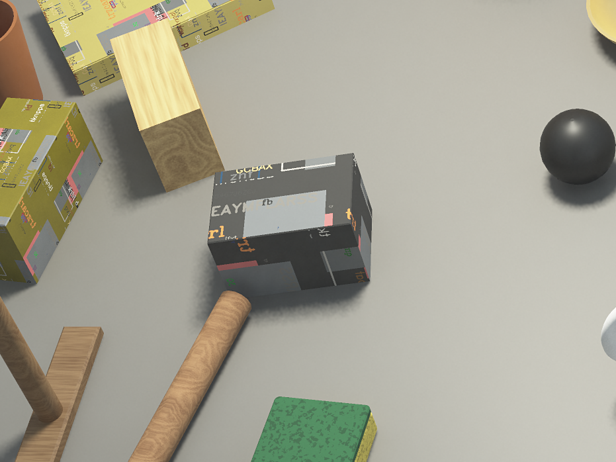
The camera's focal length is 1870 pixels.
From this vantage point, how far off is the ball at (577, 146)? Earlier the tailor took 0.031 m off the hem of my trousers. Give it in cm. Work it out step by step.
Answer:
True size ≈ 5.6 cm
Edge pixels: (540, 146), (615, 146)
Size in the image = 615 - 540 = 75 px
Distance from the camera = focal length * true size / size in the image = 1870 * 5.6 / 75 = 139.6 cm
